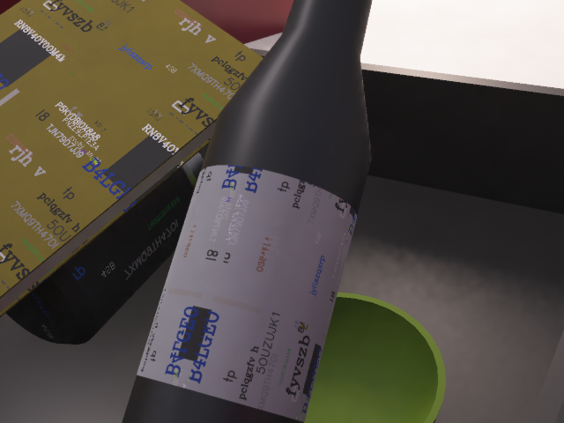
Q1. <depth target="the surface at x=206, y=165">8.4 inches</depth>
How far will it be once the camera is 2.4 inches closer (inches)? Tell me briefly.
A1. It works out to 6 inches.

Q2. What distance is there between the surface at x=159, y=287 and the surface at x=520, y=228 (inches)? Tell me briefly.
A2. I get 5.9 inches.

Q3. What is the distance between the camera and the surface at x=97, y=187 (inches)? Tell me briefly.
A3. 10.5 inches.

